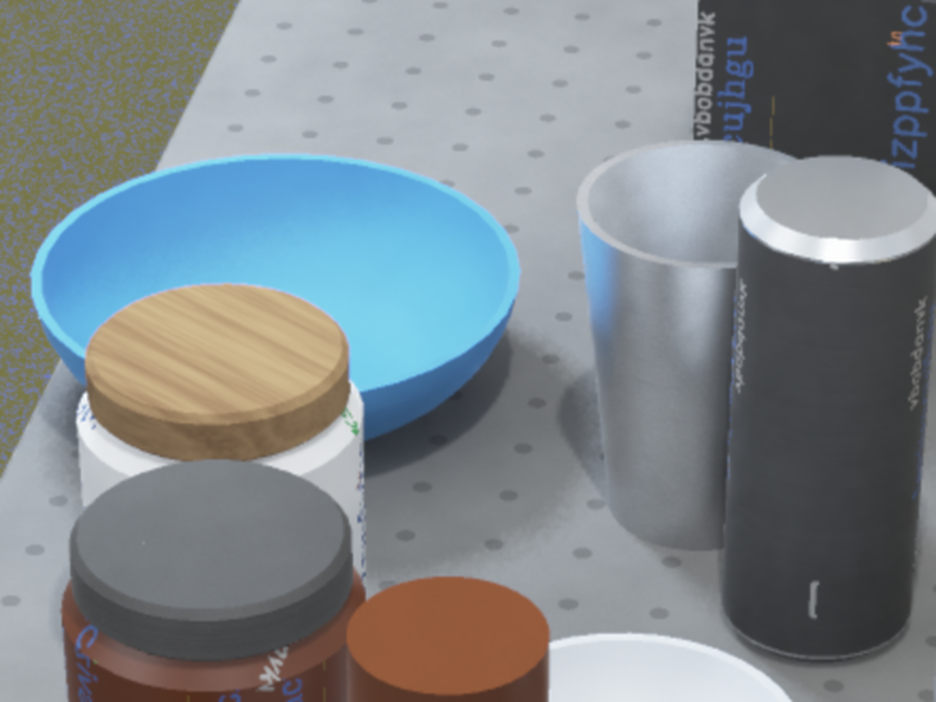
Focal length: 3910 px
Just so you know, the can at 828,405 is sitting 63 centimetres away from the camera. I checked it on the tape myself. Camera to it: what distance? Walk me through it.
Distance from the camera ≈ 63.0 cm (your figure)
No estimate is needed, so the answer is 63.0 cm.
